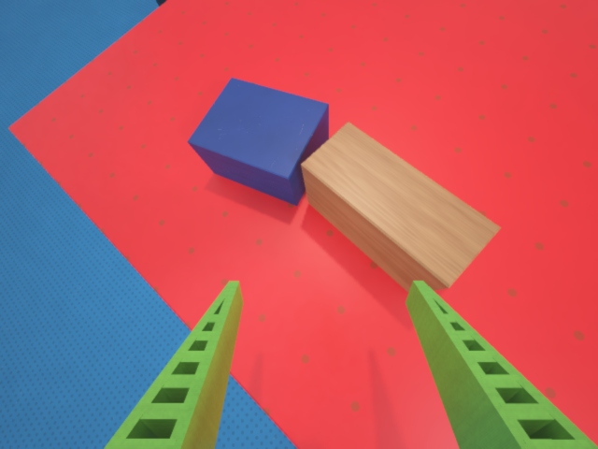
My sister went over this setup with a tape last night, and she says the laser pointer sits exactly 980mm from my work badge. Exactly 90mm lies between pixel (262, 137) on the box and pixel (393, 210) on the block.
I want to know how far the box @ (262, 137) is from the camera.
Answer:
The camera is 148mm from the box @ (262, 137).
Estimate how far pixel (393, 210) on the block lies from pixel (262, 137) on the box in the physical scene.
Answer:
I get 90mm.
